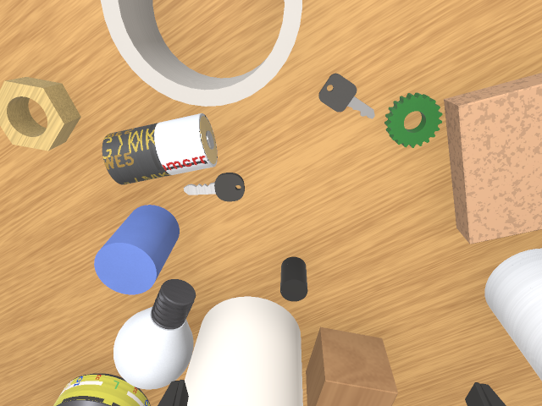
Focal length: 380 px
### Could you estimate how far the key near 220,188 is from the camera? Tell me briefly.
Depth: 257 mm.

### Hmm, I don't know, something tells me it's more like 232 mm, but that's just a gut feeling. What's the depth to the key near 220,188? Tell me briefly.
Maybe 257 mm.

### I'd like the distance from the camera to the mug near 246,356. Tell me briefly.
Looks like 245 mm.

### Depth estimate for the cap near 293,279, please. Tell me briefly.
Approximately 256 mm.

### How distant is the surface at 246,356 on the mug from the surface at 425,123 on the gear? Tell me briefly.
Approximately 185 mm.

